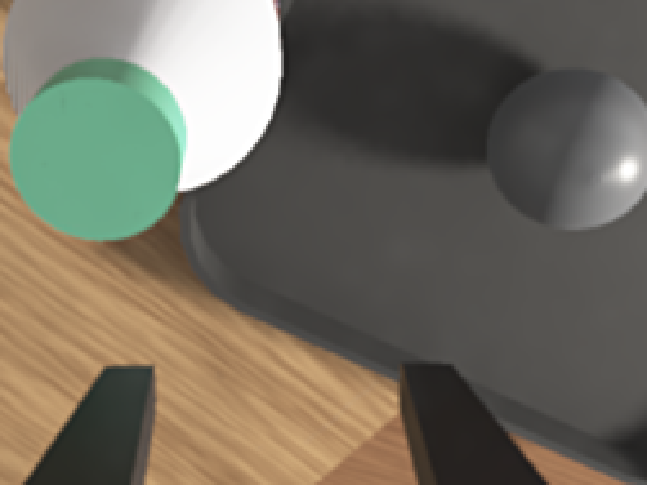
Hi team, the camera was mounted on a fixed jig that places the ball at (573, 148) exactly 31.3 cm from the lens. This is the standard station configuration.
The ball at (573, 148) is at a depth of 31.3 cm.
